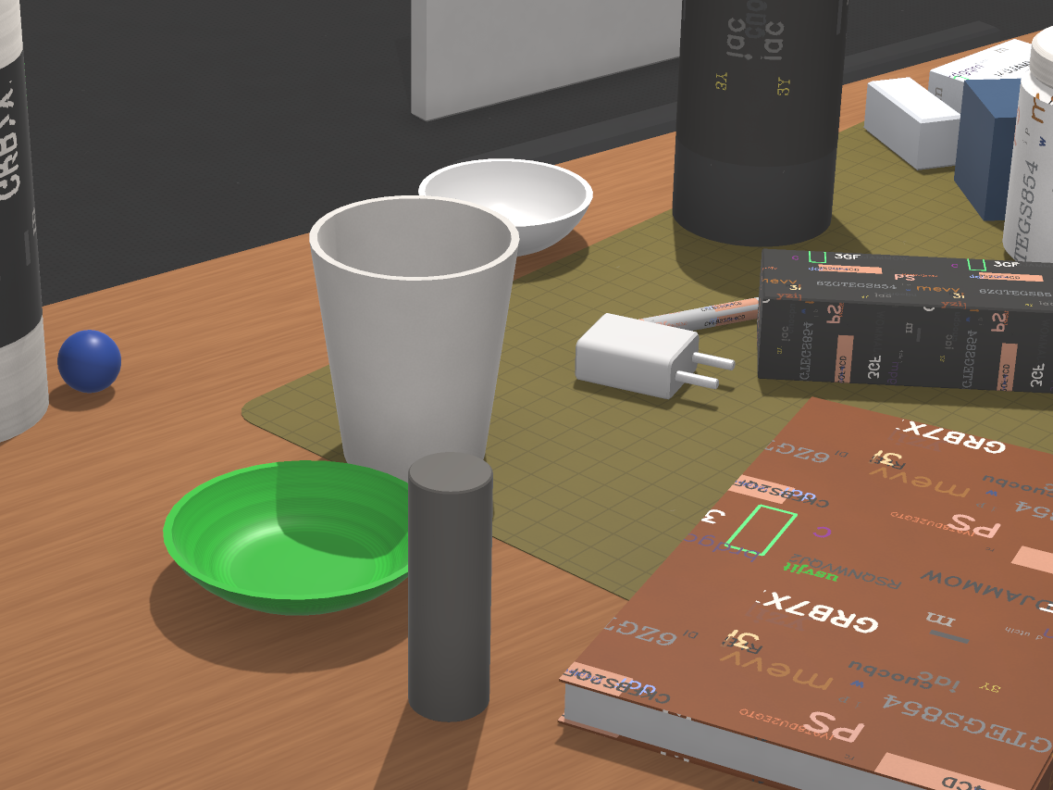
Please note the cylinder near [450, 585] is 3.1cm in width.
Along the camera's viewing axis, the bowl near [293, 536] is 110.2cm out.
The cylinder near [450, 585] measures 3.1cm across.
